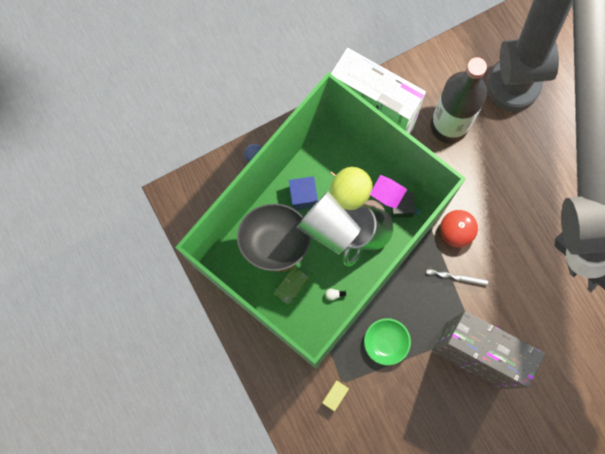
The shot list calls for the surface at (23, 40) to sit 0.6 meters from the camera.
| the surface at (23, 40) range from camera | 2.5 meters |
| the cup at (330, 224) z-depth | 1.4 meters |
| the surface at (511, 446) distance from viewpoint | 1.5 meters |
